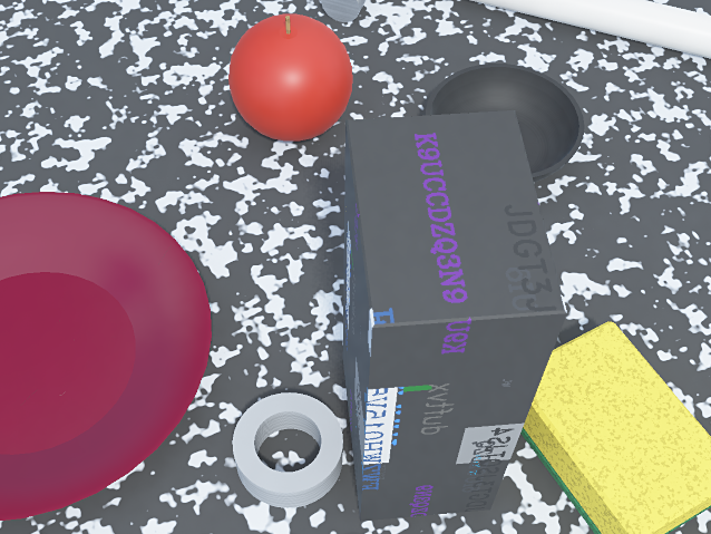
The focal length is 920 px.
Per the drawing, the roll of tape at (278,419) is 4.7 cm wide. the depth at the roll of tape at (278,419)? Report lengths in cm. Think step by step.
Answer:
Actual size = 4.7 cm (as stated)
Edge pixels: (233, 450), (342, 450)
Apparent size = 342 - 233 = 109 px
Distance from the camera = focal length * actual size / apparent size = 920 * 4.7 / 109 = 39.7 cm
